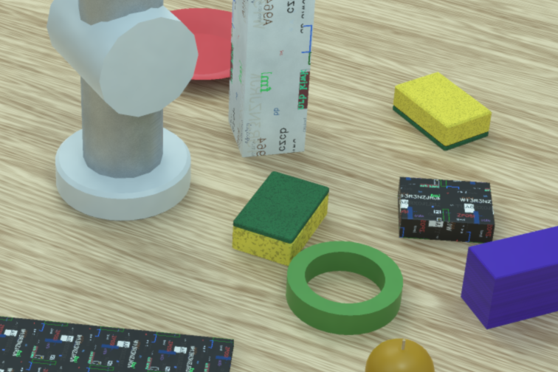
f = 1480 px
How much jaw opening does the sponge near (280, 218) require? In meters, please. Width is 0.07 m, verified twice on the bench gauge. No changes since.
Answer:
0.07 m
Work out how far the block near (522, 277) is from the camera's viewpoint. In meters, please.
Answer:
The camera is 1.34 m from the block near (522, 277).
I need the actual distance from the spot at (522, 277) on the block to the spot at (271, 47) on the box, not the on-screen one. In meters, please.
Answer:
Straight line: 0.35 m.
